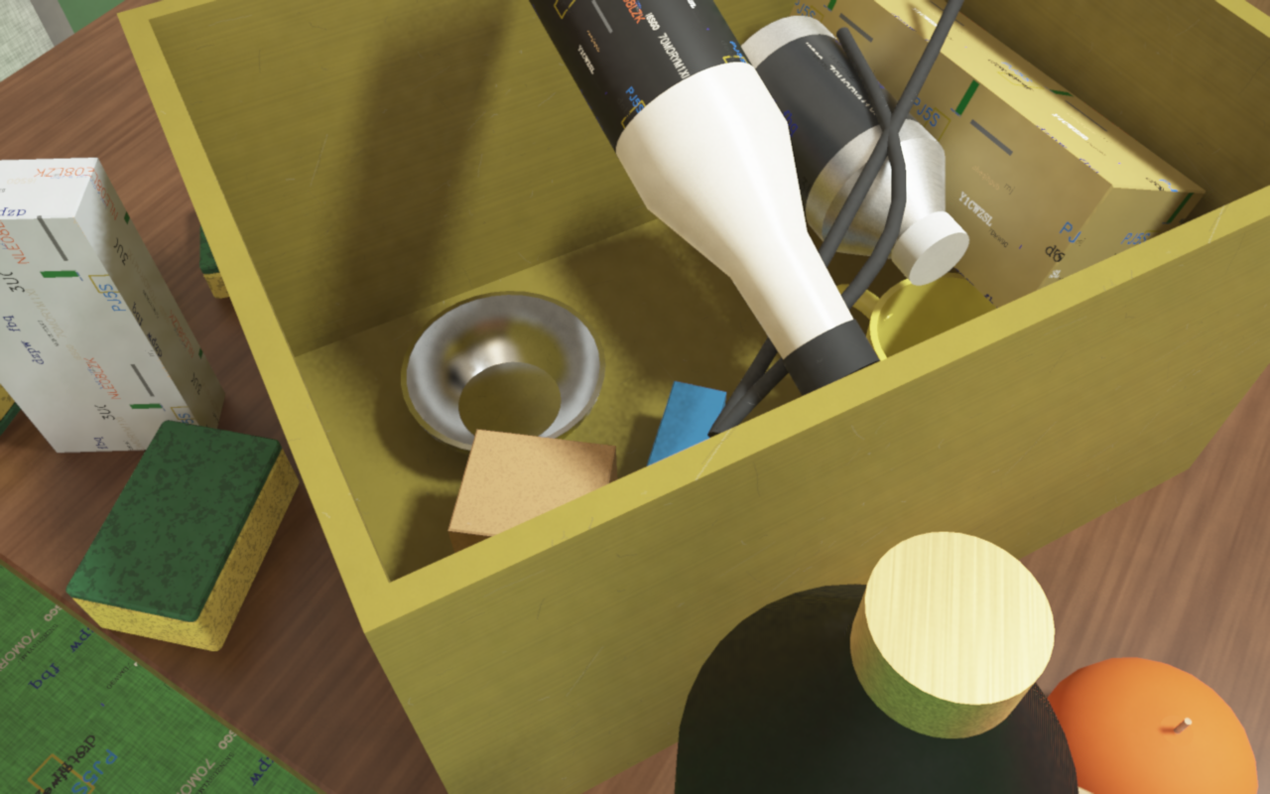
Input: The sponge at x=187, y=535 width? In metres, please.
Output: Looks like 0.072 m.
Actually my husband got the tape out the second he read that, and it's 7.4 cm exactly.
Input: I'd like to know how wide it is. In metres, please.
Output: According to the information above, 0.074 m.
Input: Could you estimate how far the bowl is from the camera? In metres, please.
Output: The camera is 0.603 m from the bowl.
